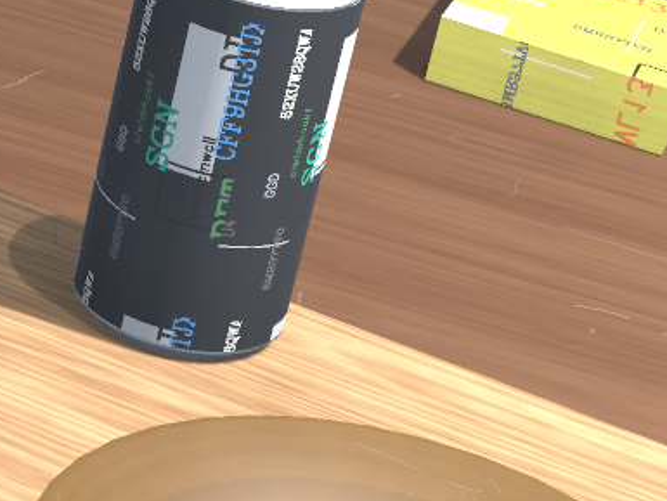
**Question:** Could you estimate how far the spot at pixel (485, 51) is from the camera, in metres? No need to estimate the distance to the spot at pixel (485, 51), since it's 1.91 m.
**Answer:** 1.91

